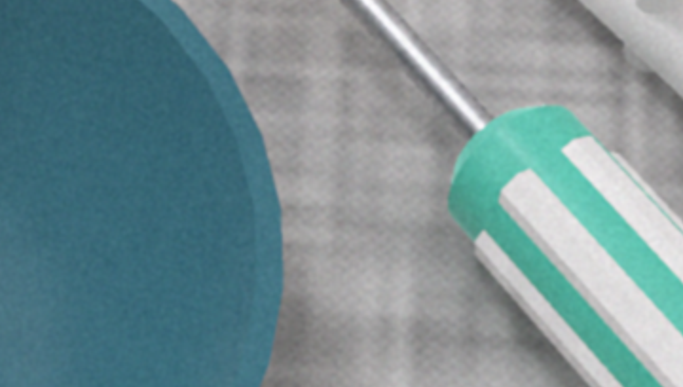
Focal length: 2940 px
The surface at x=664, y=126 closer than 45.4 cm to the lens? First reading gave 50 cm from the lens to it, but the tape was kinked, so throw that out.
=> yes
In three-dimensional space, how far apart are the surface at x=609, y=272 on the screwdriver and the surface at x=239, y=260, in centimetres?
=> approx. 4.3 cm
